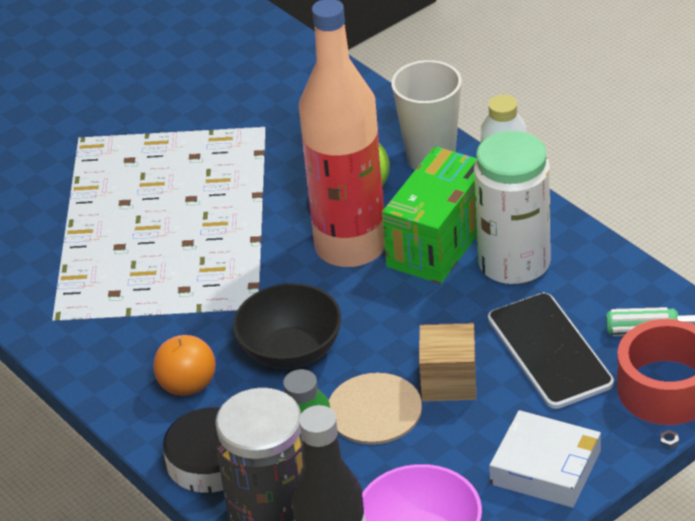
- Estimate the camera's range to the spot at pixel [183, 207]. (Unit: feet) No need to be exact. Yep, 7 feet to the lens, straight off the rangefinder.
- The camera is 7 feet from the spot at pixel [183, 207].
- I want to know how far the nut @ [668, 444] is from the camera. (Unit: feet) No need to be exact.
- It's 6 feet away.
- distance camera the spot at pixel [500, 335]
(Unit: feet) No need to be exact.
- 6 feet.
